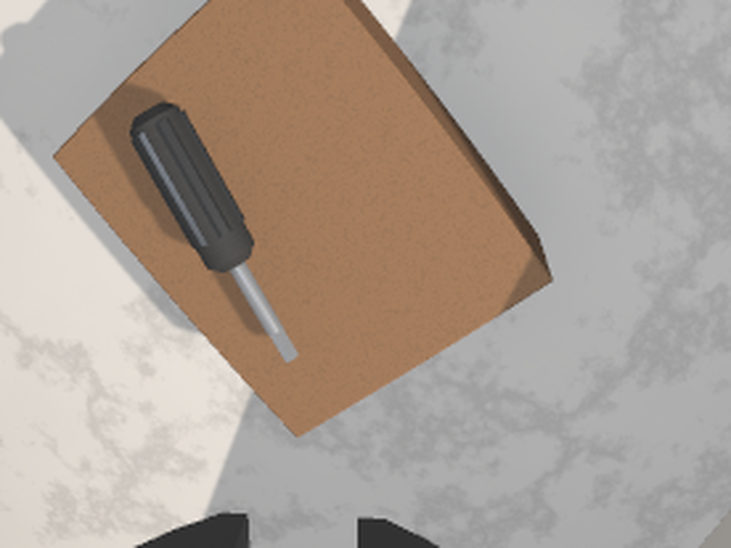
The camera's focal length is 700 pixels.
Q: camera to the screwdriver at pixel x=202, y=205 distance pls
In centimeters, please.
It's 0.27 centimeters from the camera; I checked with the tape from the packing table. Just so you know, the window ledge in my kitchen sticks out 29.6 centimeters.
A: About 18.4 centimeters, going by the photo. Is 0.27 centimeters a typo?
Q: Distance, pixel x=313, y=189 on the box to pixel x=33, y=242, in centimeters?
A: roughly 14 centimeters
